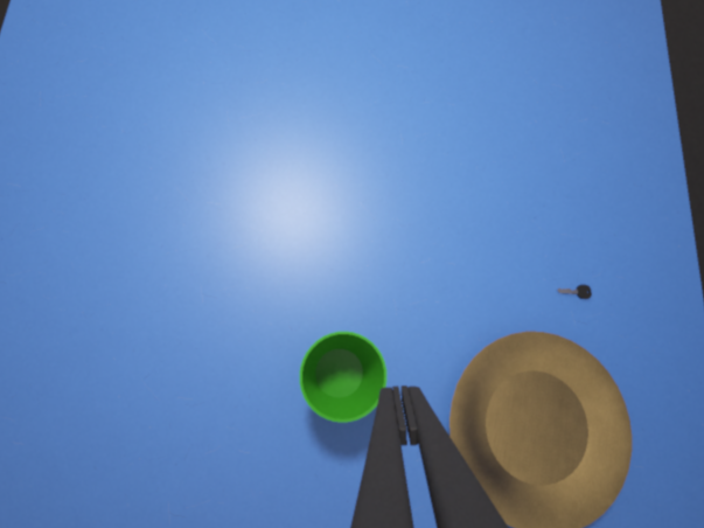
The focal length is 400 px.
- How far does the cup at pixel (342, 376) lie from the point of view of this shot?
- 48.6 centimetres
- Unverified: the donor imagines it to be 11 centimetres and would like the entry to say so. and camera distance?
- 48.6 centimetres
